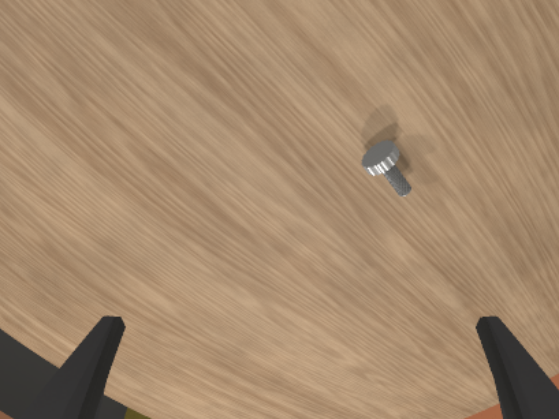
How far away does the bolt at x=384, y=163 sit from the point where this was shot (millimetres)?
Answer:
182 millimetres, roughly.
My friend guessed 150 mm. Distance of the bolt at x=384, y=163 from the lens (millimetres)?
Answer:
Roughly 182 millimetres.
